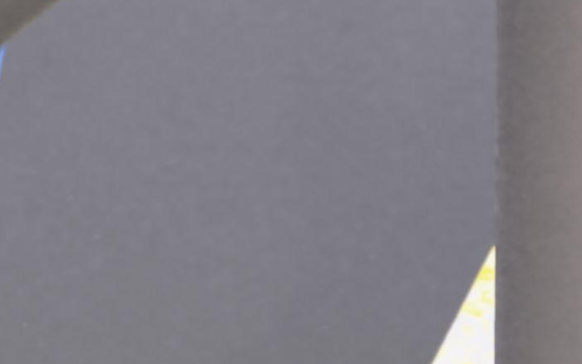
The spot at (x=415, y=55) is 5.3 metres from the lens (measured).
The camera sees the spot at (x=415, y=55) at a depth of 5.3 metres.
